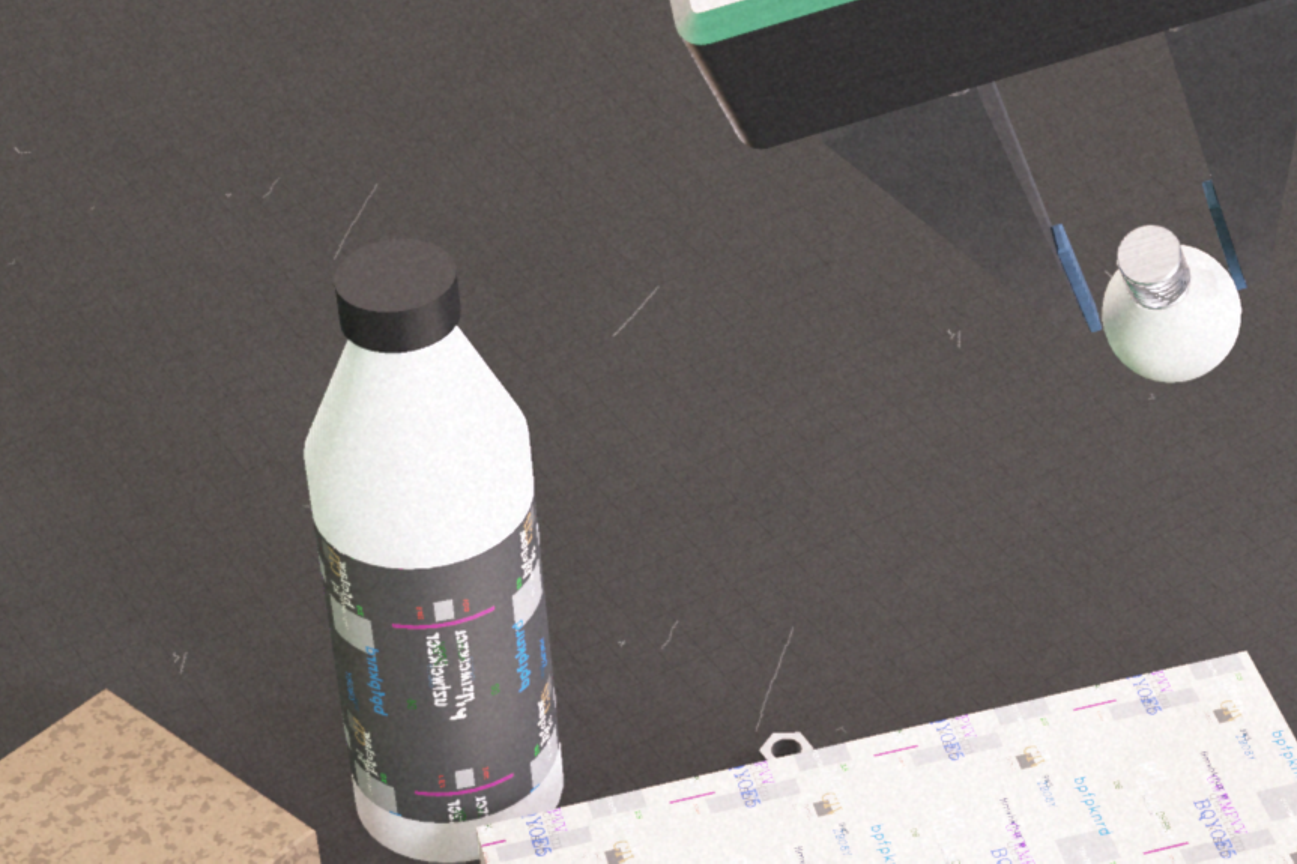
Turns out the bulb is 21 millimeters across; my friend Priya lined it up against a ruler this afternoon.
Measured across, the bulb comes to 21 millimeters.
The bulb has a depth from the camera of 550 millimeters.
